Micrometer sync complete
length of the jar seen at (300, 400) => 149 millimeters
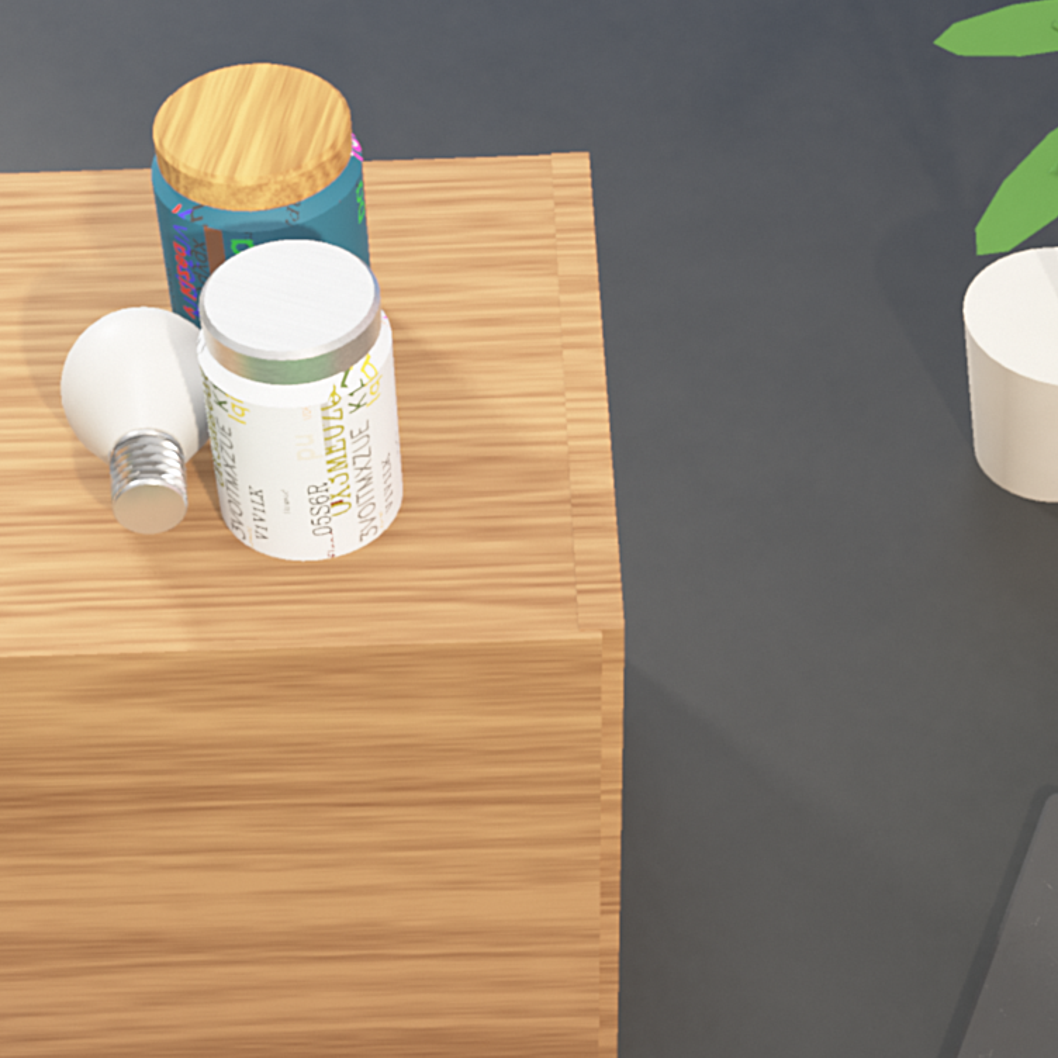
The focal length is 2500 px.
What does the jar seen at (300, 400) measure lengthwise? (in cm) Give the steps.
Actual span ≈ 14.9 cm, as given
So the length is 14.9 cm.
